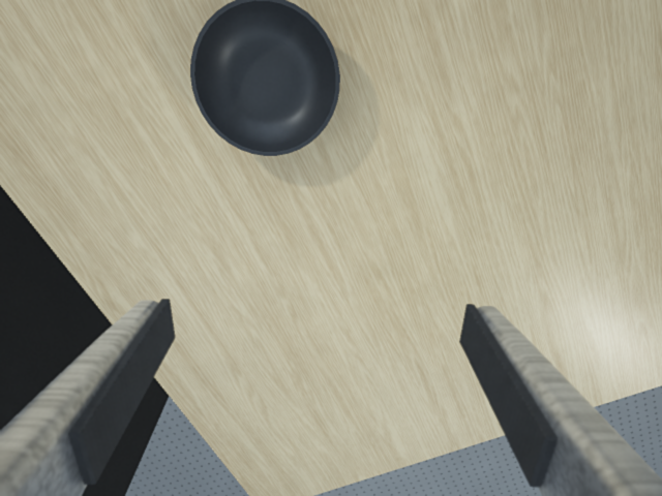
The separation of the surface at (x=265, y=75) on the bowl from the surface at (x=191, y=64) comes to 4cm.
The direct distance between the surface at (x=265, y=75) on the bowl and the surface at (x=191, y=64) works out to 4cm.
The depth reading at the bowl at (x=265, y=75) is 23cm.
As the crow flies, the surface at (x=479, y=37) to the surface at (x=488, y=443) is 130cm.
